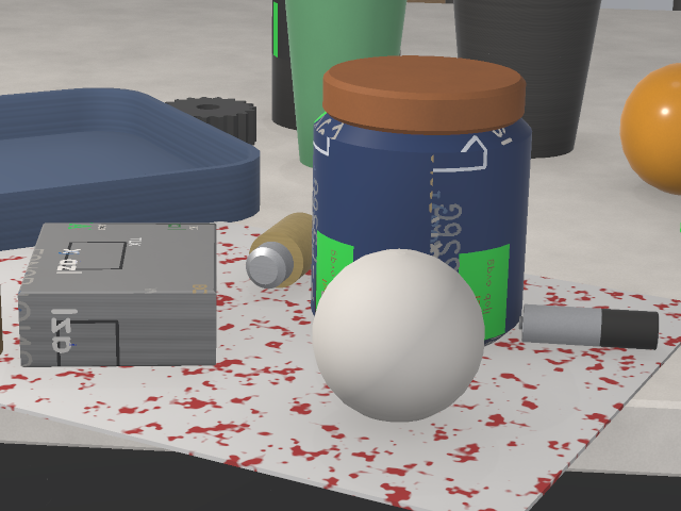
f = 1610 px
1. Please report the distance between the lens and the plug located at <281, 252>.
645 mm
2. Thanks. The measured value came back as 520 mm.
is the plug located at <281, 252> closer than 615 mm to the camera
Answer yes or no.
yes
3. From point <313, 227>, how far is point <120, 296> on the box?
66 mm
